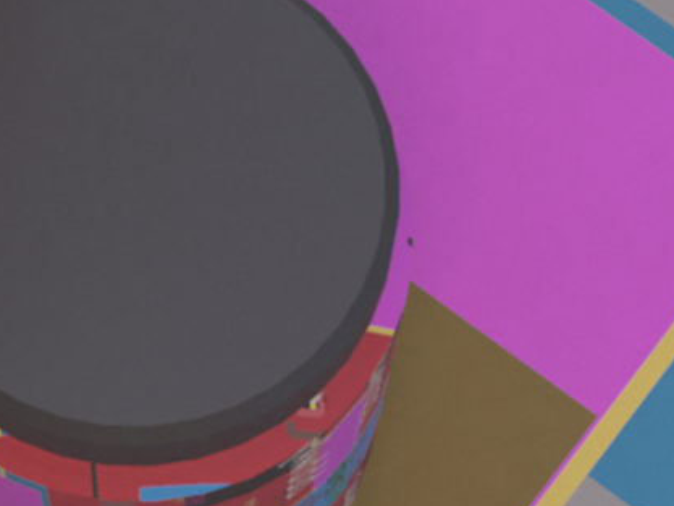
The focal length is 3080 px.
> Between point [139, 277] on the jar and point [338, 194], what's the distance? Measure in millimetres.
27mm
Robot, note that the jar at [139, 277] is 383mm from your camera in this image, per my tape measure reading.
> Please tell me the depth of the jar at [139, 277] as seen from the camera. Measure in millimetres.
383mm
